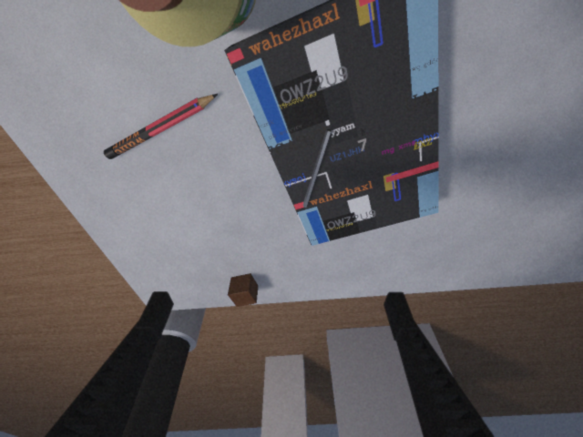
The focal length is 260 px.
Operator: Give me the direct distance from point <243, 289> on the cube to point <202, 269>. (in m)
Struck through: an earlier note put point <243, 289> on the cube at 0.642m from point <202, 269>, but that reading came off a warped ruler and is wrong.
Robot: 0.067
